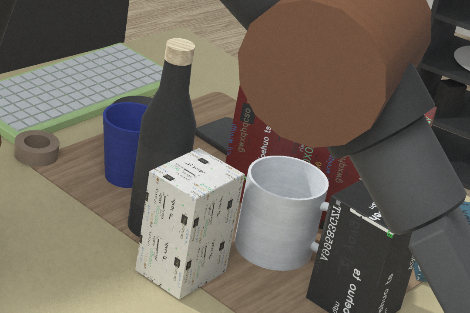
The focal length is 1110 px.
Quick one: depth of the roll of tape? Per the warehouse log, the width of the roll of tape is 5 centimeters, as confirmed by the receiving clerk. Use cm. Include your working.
Actual size = 5.0 cm (as stated)
Opposite edges: (14, 146), (58, 149)
Size in the image = √((58 − 14)² + (149 − 146)²) = 44 px
Depth = focal length × actual size / size in the image = 1110 × 5.0 / 44 = 126.1 cm
